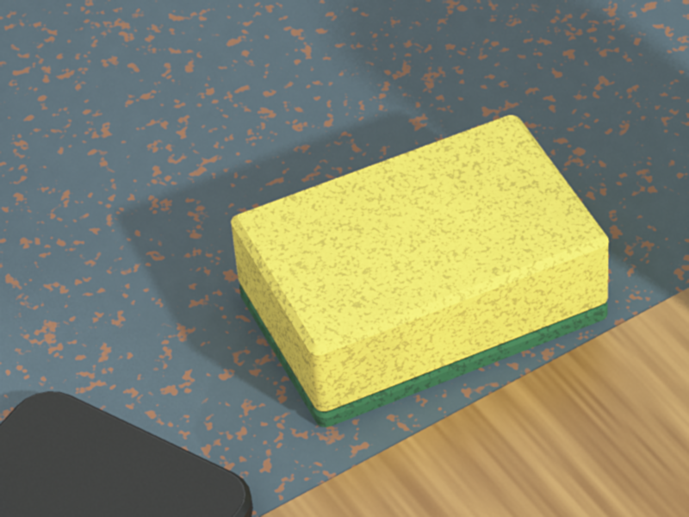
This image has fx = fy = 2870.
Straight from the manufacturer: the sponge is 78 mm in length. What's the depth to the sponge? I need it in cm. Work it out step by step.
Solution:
True size ≈ 7.8 cm, as given
Edges: (260, 329), (582, 204)
Size in the image = sqrt((582 - 260)^2 + (329 - 204)^2) = 345 px
Distance = focal length * true size / size in the image = 2870 * 7.8 / 345 = 64.9 cm
